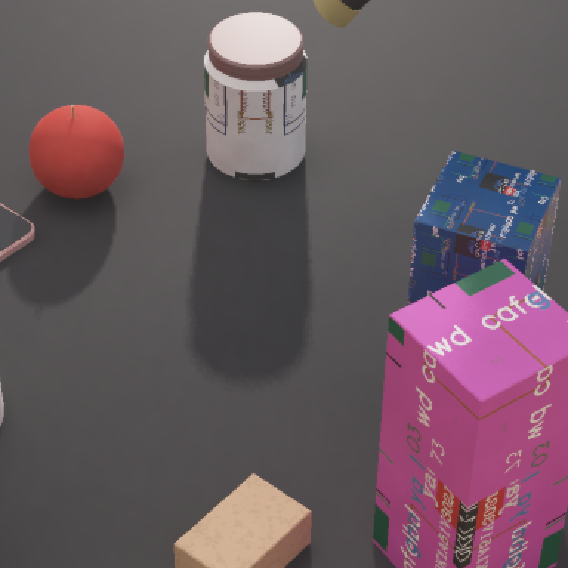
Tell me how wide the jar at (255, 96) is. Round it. About 7cm.
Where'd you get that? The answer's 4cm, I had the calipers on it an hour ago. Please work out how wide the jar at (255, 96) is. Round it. 4cm wide.
